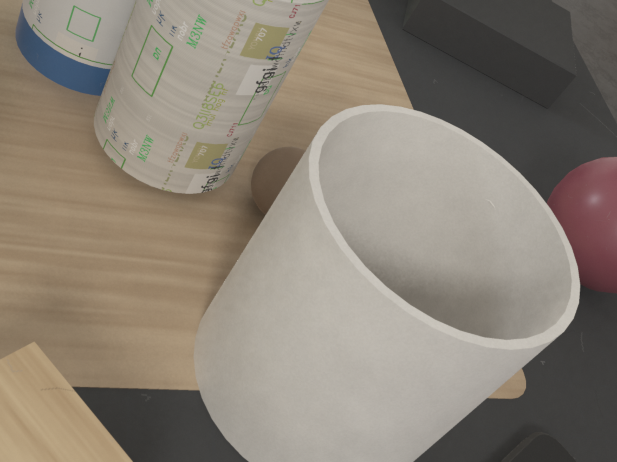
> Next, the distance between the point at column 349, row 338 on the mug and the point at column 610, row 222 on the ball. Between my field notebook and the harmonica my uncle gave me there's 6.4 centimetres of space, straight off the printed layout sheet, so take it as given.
About 19.6 centimetres apart.
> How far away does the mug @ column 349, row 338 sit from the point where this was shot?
22.3 centimetres or so.
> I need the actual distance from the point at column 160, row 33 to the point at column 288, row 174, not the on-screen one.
About 7.6 centimetres, straight-line.
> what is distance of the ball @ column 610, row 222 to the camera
Depth: 37.1 centimetres.
